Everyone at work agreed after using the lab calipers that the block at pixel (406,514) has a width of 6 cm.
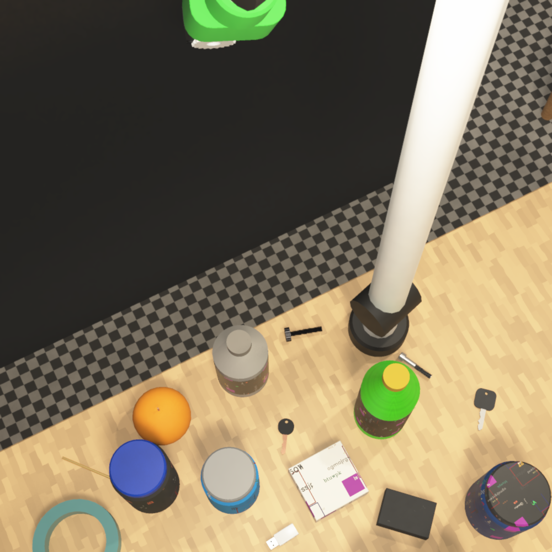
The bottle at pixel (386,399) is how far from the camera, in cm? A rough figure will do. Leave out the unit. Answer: 144
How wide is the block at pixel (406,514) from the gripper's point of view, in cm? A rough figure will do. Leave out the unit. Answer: 6
